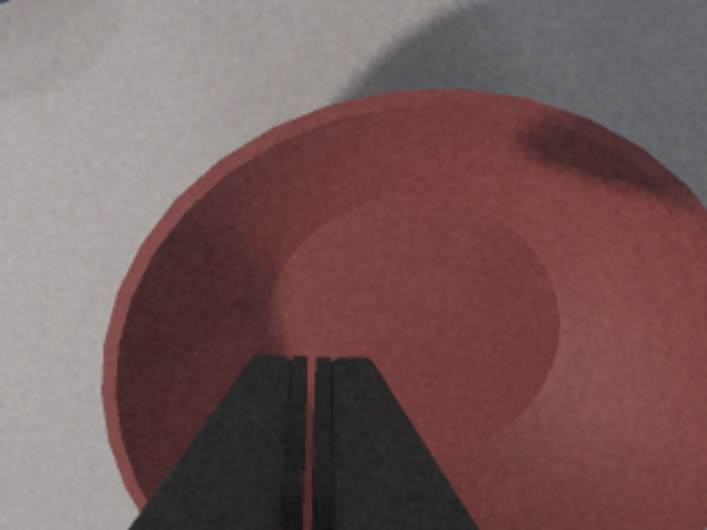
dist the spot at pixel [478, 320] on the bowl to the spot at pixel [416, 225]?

Looks like 3 centimeters.

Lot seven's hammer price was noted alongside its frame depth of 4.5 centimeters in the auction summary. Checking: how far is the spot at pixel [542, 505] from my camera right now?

Roughly 19 centimeters from the viewpoint.

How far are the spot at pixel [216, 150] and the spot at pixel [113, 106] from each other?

Roughly 2.6 centimeters.

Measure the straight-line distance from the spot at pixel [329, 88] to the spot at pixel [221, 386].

The distance is about 7.7 centimeters.

